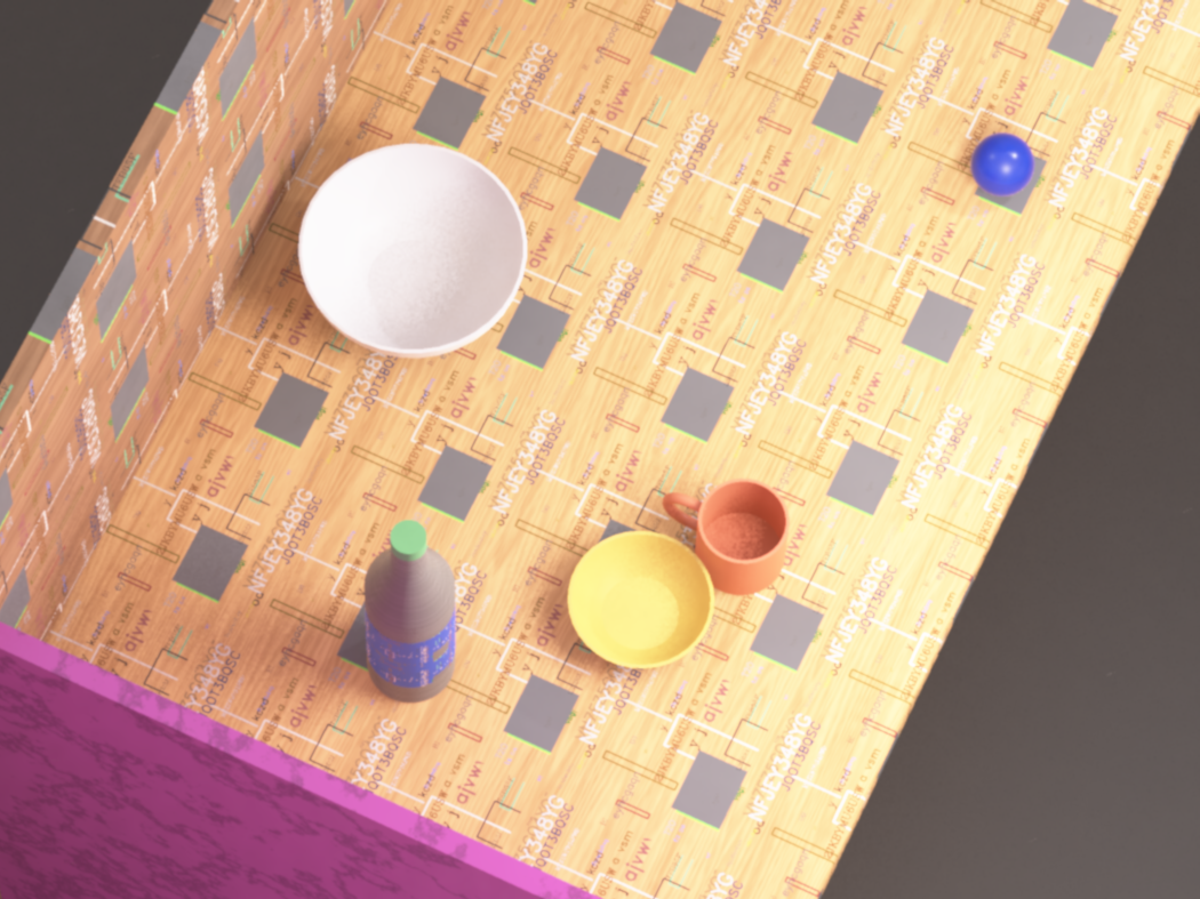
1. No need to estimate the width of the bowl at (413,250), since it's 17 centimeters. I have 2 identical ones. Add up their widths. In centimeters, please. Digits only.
34
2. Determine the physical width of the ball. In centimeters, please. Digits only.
5
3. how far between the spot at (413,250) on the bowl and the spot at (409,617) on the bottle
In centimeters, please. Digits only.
39
